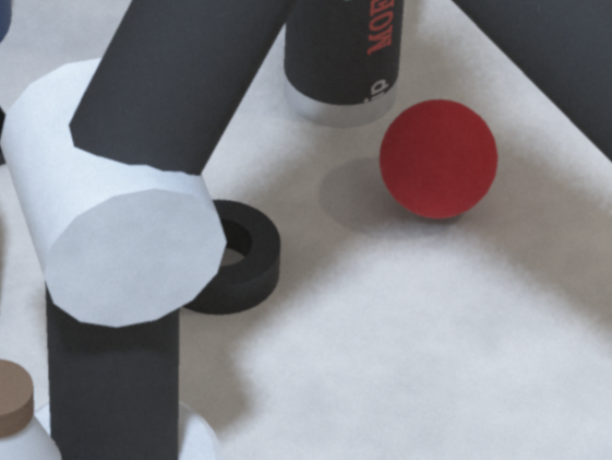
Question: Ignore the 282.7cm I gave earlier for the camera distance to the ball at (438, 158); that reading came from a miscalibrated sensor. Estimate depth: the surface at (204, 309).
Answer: I'd estimate 139.1cm.

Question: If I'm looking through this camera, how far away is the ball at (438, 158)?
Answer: Estimated at 140.5cm.

